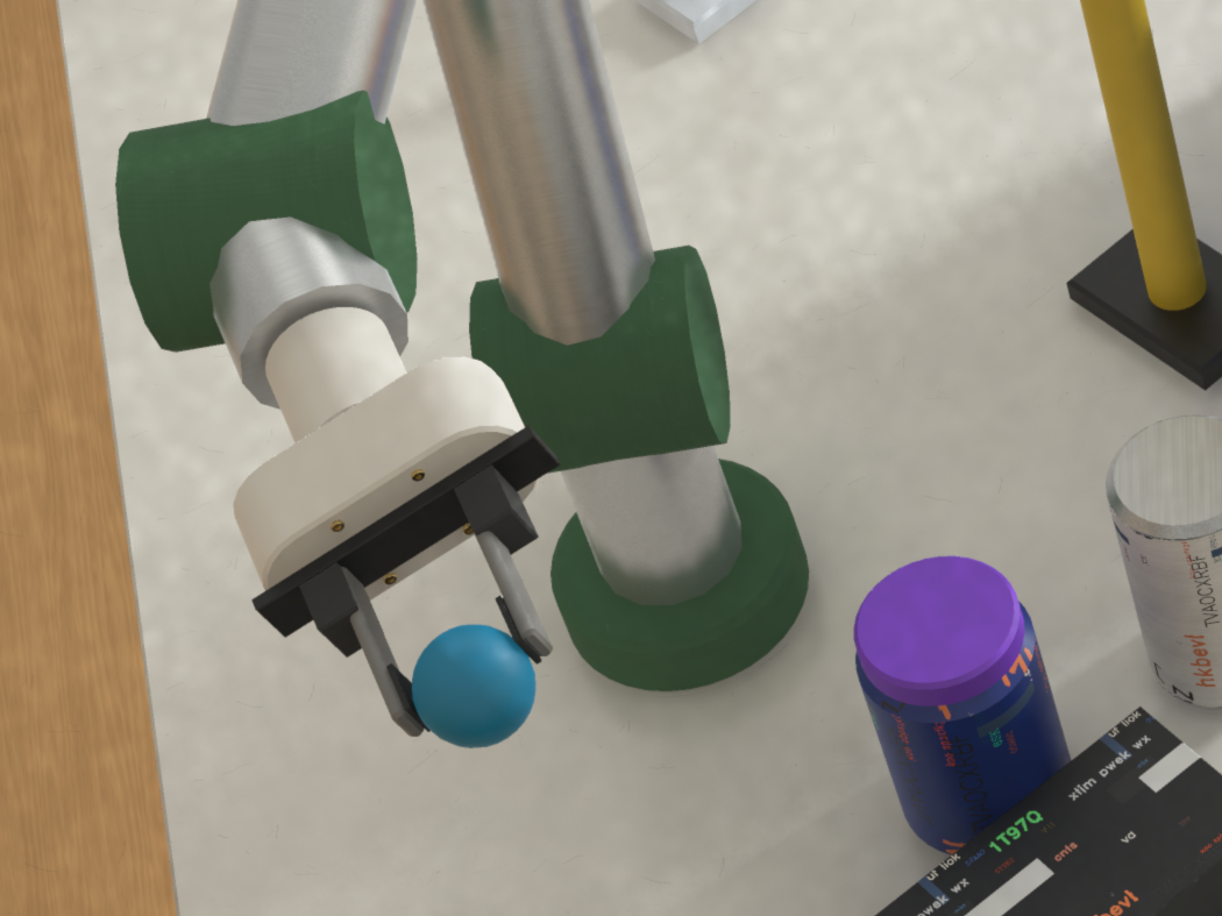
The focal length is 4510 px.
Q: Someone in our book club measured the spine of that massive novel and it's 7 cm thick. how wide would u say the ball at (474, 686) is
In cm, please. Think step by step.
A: Depth ≈ 154.4 cm
Opposite edges: (430, 642), (517, 730)
Span in pixels = sqrt((517 - 430)^2 + (730 - 642)^2) = 124 px
True span = depth * span in pixels / focal length = 154.4 * 124 / 4510 = 4.2 cm
